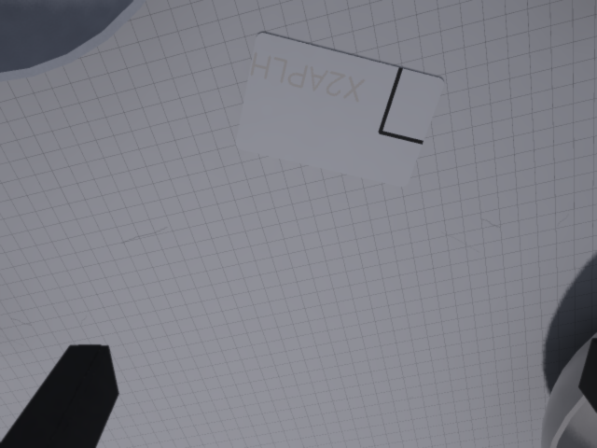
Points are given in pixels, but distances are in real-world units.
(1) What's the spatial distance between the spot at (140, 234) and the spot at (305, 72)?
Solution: 4.7 inches
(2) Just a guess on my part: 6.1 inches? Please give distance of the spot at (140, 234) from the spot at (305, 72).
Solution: 4.7 inches
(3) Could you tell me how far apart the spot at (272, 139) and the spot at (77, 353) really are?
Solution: 6.5 inches
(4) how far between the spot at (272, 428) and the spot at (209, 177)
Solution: 6.9 inches
